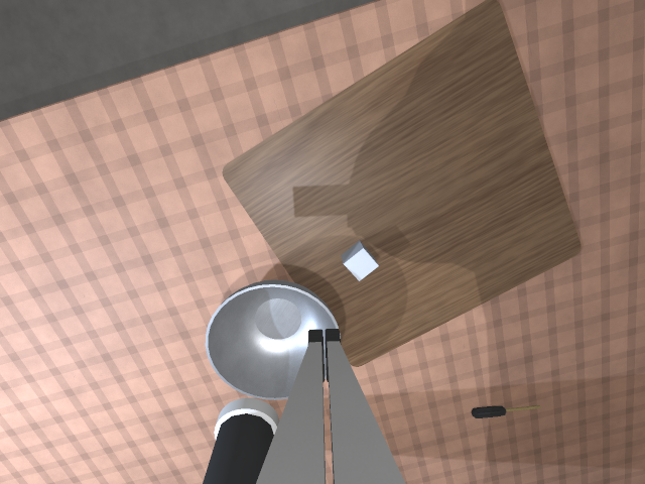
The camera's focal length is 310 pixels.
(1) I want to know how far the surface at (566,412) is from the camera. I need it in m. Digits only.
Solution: 0.488
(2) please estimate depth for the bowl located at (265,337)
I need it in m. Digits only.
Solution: 0.415
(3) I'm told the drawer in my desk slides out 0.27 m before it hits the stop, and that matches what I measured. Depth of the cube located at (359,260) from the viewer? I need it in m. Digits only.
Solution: 0.361
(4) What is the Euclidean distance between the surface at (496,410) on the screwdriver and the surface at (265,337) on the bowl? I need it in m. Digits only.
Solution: 0.359
